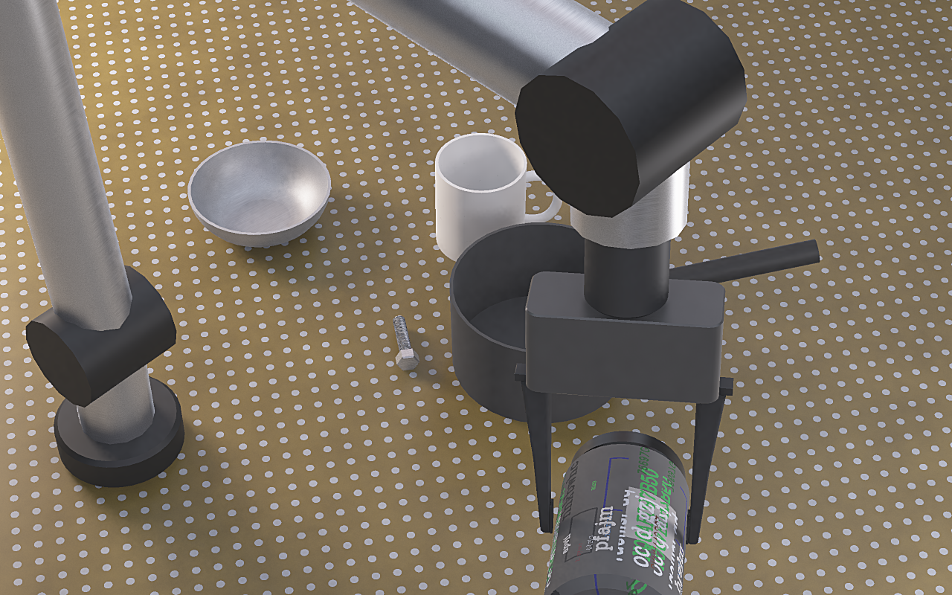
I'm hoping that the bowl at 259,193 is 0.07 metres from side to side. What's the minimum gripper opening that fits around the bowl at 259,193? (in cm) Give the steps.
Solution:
Depth ≈ 186.7 cm
Edges: (187, 194), (329, 194)
Size in the image = 329 − 187 = 142 px
Focal length ≈ 1860 px
True size = depth × size in the image ÷ focal length = 186.7 × 142 ÷ 1860 = 14.3 cm
